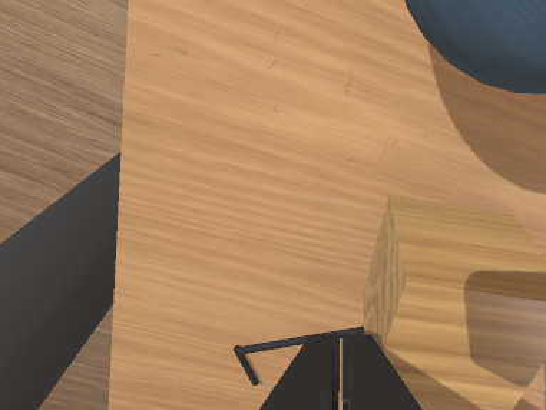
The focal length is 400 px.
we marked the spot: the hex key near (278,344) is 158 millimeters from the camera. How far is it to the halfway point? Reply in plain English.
That would be 79 millimeters.

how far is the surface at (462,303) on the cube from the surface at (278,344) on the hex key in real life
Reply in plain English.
89 millimeters

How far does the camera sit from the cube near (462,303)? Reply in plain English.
Depth: 86 millimeters.

